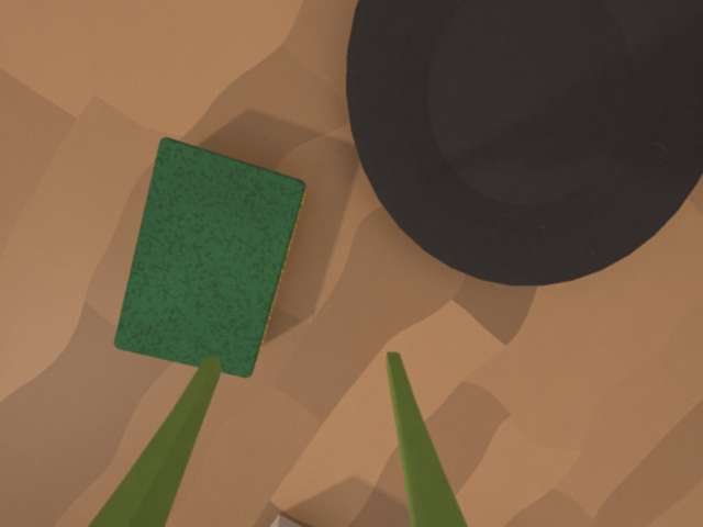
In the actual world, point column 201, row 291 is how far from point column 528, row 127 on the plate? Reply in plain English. About 181 millimetres.
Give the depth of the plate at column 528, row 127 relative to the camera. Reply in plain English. The camera is 189 millimetres from the plate at column 528, row 127.
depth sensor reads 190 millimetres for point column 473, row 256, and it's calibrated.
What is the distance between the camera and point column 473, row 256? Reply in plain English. 190 millimetres.
